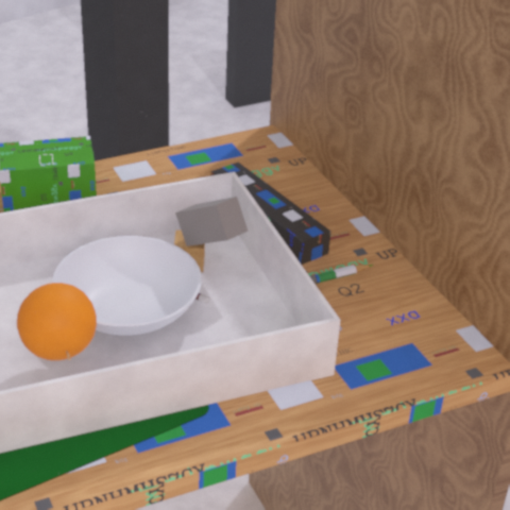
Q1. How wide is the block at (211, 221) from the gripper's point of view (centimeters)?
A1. 4.6

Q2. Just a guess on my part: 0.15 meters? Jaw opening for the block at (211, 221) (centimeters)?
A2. 4.6

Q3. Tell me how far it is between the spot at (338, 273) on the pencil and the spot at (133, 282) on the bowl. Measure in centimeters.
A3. 24.1

